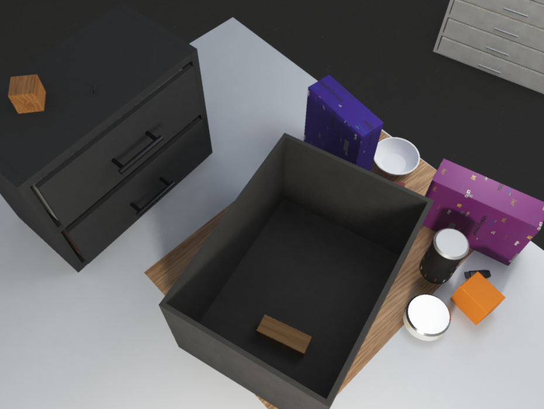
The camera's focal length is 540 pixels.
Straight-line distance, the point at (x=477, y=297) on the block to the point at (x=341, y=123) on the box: 42 cm.
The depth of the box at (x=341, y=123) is 108 cm.
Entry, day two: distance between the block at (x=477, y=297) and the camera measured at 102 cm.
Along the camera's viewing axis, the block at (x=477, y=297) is 102 cm out.
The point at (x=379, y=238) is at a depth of 112 cm.
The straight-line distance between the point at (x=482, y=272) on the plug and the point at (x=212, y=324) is 56 cm.
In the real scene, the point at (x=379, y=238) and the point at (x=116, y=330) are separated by 56 cm, point to point.
